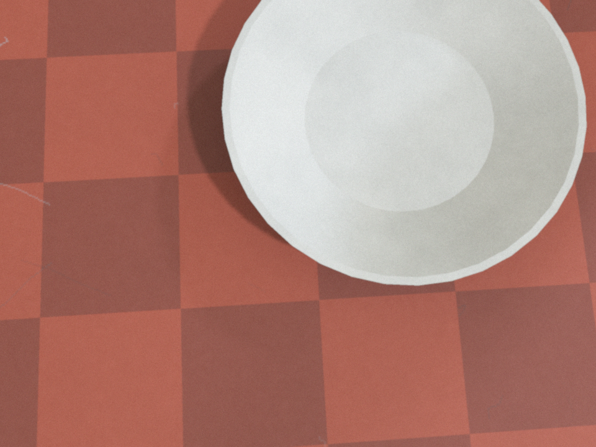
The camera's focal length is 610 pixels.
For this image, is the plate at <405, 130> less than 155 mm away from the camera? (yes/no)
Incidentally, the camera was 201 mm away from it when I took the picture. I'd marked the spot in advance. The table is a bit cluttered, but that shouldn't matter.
no
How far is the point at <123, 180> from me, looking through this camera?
204 mm
